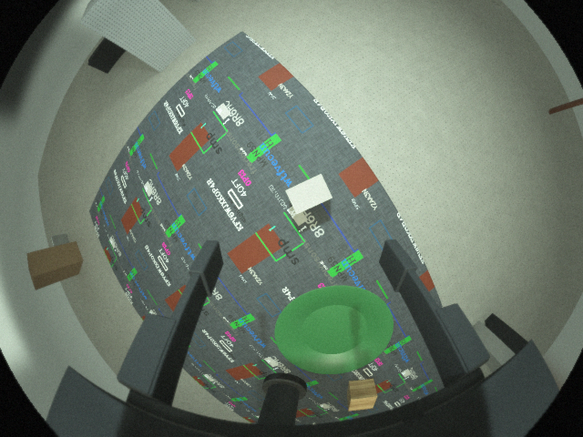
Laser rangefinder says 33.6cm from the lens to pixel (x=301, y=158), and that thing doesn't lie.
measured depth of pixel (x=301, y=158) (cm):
33.6
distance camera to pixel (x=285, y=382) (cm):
36.9
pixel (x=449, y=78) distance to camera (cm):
99.6
